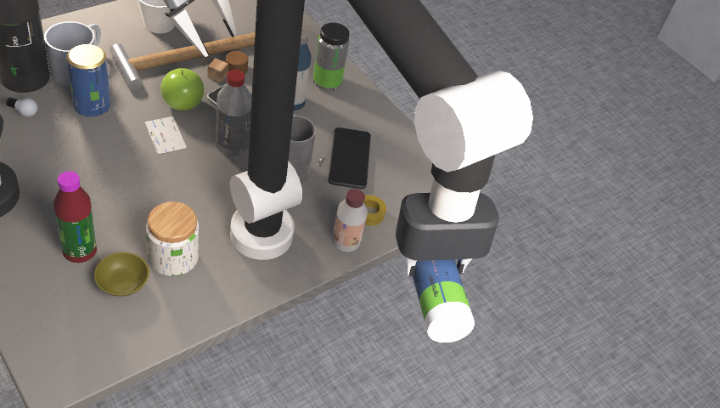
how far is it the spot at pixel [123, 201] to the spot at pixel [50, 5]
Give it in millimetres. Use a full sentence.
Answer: The straight-line distance between the spot at pixel [123, 201] and the spot at pixel [50, 5] is 1742 millimeters.
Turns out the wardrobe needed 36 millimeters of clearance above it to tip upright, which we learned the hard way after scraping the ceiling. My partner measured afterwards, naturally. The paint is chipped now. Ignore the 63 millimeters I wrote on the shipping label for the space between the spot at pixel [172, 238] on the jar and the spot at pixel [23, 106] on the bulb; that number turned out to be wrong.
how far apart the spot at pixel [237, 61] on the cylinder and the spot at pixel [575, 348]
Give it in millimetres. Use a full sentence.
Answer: A string stretched from the spot at pixel [237, 61] on the cylinder to the spot at pixel [575, 348] would measure 1225 millimeters.
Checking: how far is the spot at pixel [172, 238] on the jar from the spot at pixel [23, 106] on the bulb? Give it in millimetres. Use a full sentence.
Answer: The spot at pixel [172, 238] on the jar and the spot at pixel [23, 106] on the bulb are 449 millimeters apart.
